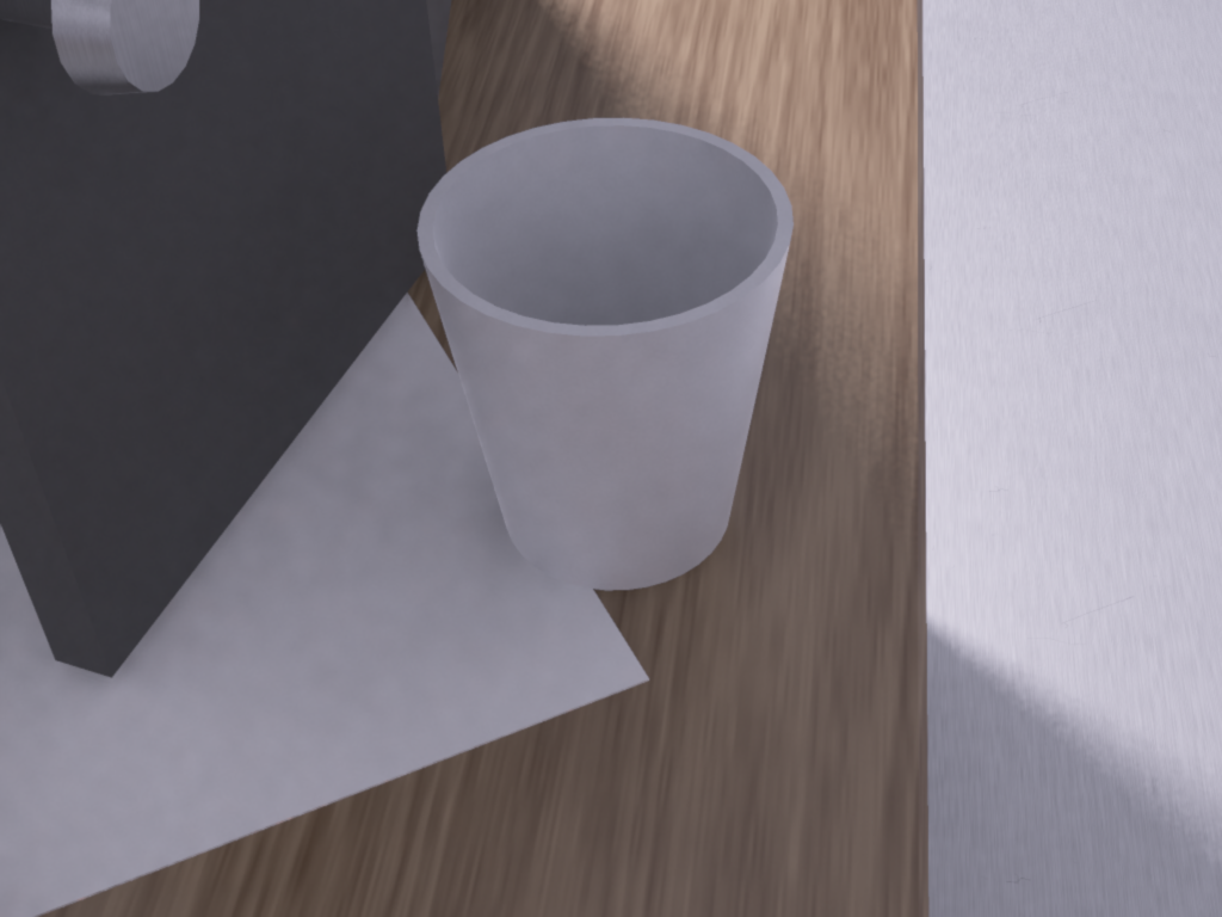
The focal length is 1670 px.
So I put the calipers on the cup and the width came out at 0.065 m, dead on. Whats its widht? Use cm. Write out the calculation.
Actual span ≈ 6.5 cm (given)
So the width is 6.5 cm.
